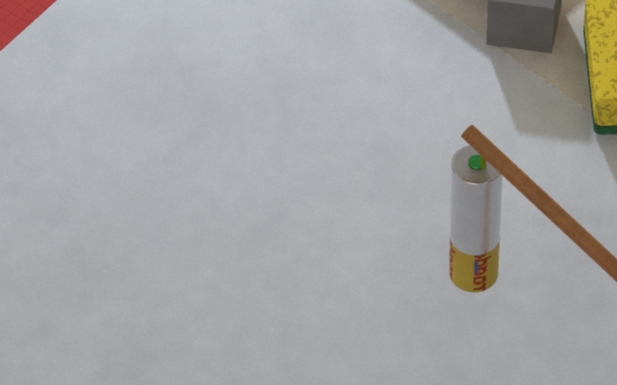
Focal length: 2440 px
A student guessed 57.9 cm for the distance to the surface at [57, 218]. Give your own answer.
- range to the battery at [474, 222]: 86.7 cm.
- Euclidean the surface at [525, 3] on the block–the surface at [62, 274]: 26.6 cm.
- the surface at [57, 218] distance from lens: 118.1 cm.
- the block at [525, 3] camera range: 121.1 cm.
